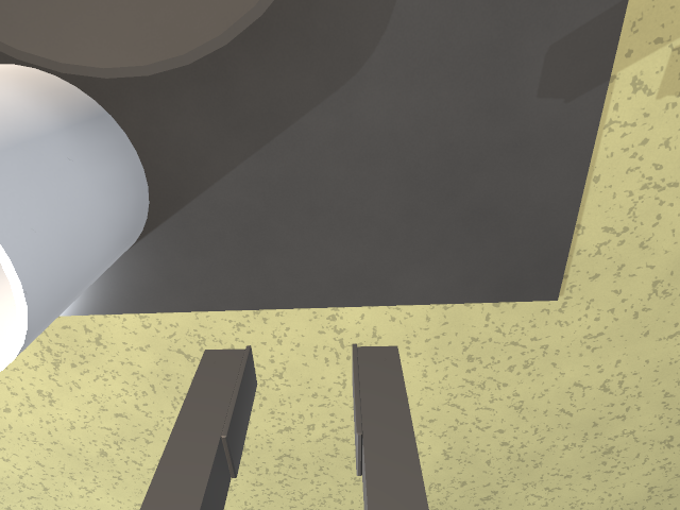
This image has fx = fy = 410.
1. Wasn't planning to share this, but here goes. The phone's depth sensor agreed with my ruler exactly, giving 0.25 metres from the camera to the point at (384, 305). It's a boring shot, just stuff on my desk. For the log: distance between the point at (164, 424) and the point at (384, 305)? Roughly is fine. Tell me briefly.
I get 0.2 metres.
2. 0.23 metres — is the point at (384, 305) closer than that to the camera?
no
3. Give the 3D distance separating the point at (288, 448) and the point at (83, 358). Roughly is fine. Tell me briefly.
I get 0.17 metres.
